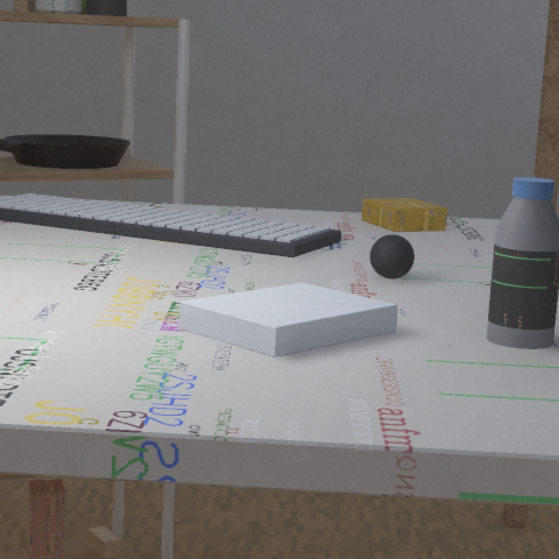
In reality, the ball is 41 mm wide.
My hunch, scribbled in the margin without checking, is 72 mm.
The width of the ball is 41 mm.
